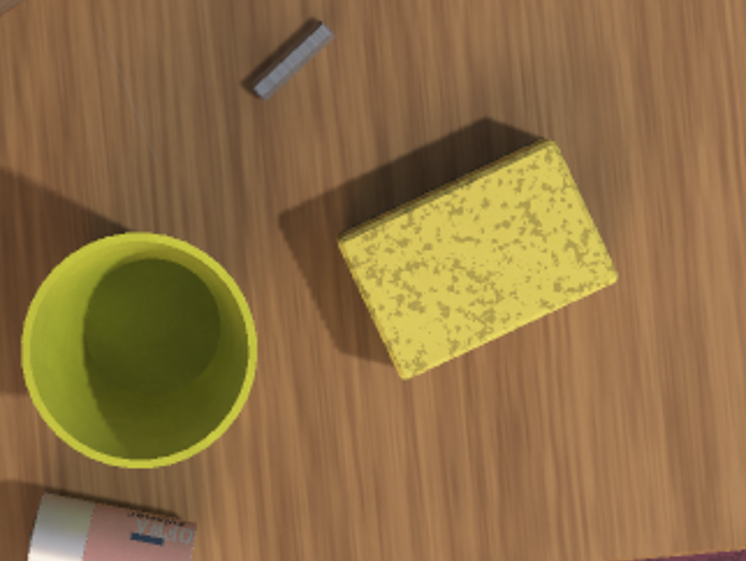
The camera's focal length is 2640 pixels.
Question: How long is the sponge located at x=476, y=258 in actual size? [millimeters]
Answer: About 90mm

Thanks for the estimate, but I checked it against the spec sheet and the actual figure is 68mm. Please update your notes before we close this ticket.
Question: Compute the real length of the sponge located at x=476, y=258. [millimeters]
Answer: 68mm

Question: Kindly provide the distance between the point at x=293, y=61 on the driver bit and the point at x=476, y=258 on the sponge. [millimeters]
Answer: About 79mm

